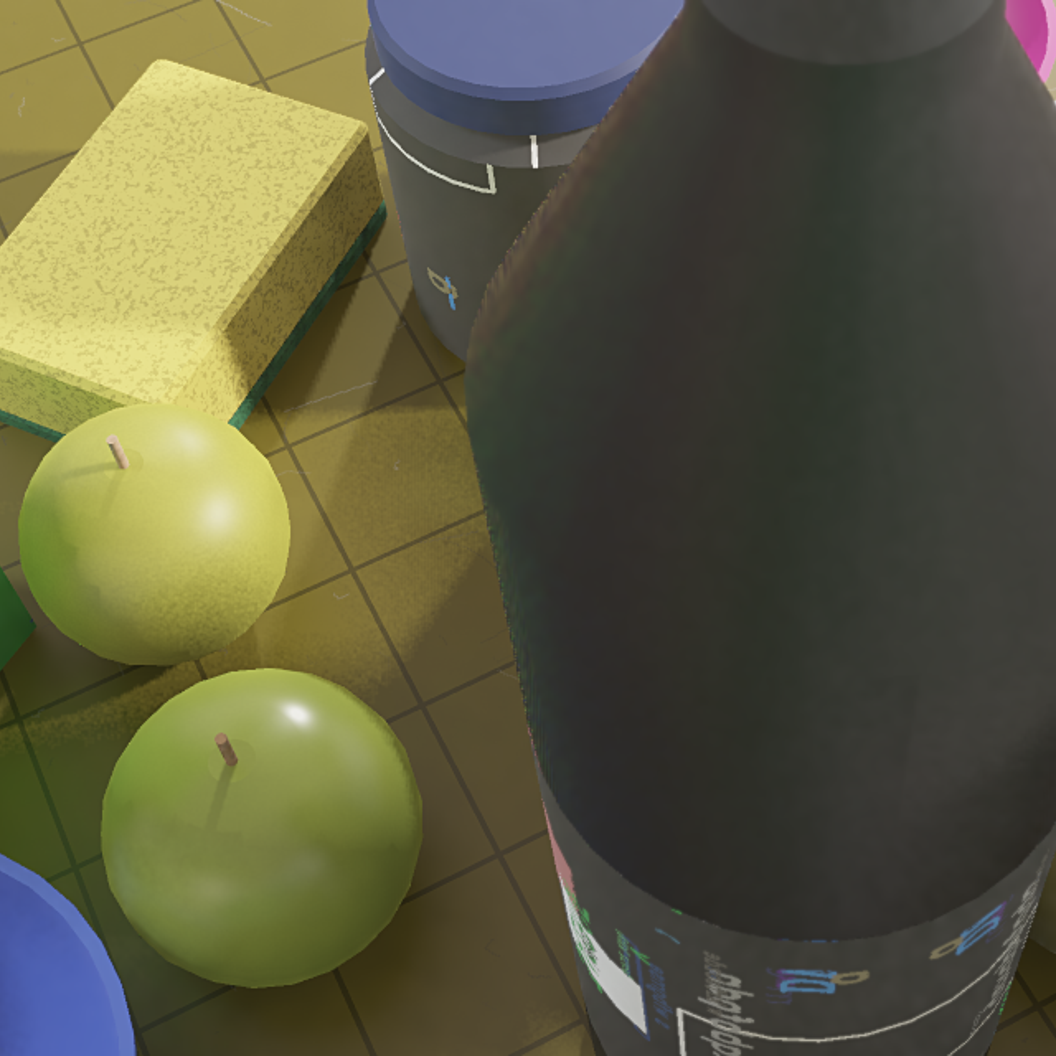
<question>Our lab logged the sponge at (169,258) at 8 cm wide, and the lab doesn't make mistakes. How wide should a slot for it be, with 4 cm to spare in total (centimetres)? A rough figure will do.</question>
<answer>That would be 12 cm.</answer>
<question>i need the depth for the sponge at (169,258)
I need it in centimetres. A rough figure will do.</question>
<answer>The camera is 52 cm from the sponge at (169,258).</answer>
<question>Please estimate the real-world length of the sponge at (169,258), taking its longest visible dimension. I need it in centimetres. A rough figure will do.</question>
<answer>It's 12 cm long.</answer>
